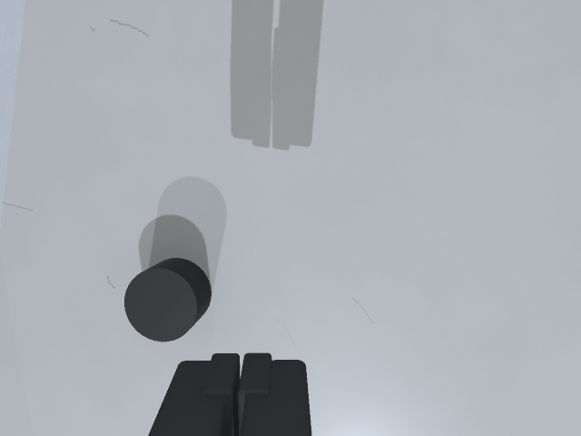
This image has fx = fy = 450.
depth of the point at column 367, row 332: 17.8cm
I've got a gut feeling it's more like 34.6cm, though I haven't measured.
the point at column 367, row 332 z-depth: 17.8cm
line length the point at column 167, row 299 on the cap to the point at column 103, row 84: 8.8cm
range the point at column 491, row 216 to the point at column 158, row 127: 13.2cm
